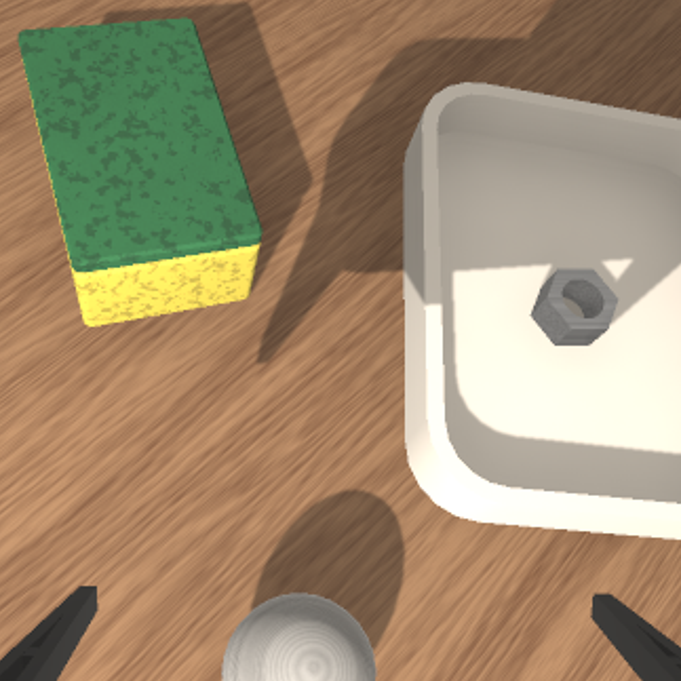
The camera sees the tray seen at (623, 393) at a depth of 28 cm.
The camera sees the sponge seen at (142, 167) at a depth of 23 cm.
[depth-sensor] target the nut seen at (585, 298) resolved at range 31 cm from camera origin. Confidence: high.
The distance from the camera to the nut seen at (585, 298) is 31 cm.
